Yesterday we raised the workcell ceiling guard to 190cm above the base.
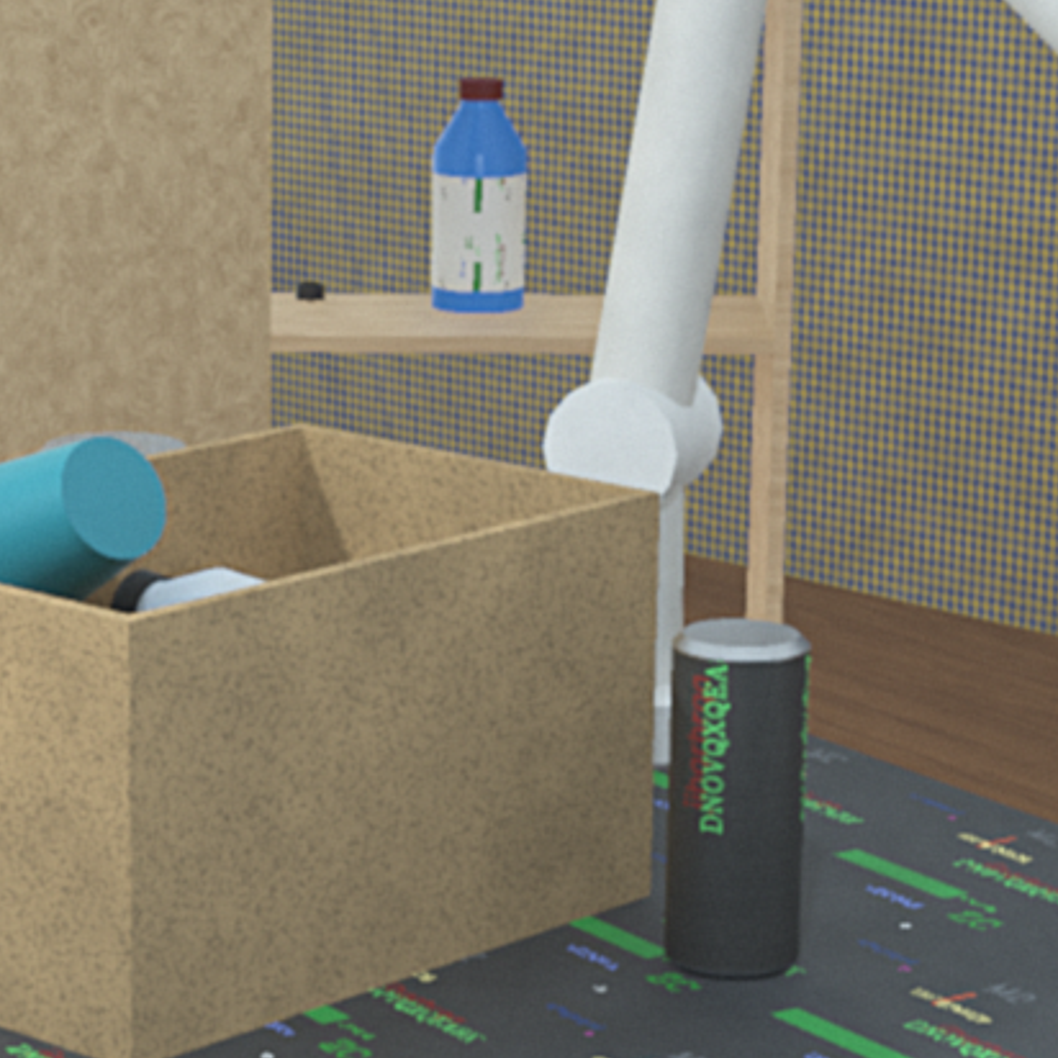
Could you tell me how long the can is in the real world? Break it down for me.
Depth: about 173.9 cm
Edges: (731, 980), (741, 620)
Size in the image = sqrt((741 - 731)^2 + (980 - 620)^2) = 360 px
Focal length: about 4500 px
Actual size = depth * size in the image / focal length = 173.9 * 360 / 4500 = 13.9 cm
